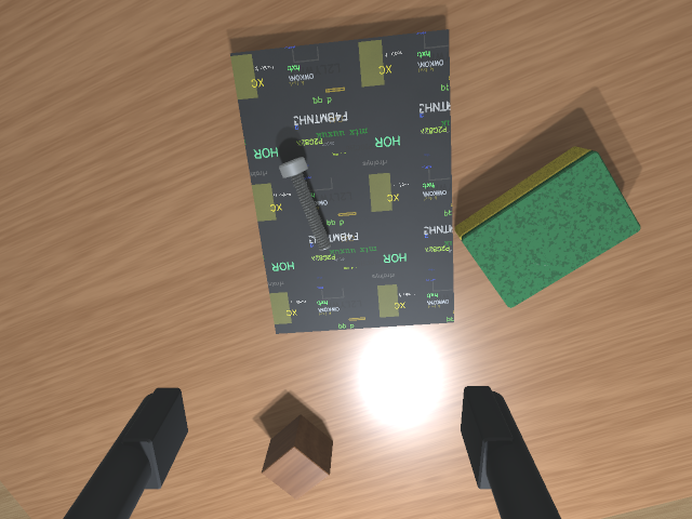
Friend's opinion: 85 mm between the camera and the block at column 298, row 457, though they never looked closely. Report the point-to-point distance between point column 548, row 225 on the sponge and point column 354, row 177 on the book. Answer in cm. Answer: 14 centimetres
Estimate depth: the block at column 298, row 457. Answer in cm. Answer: 38.3 centimetres
